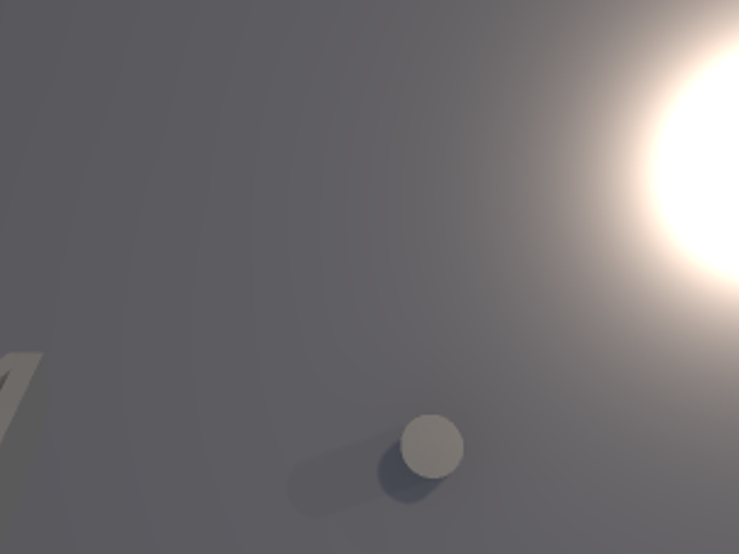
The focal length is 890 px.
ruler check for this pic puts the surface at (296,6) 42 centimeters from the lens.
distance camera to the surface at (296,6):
42 centimeters
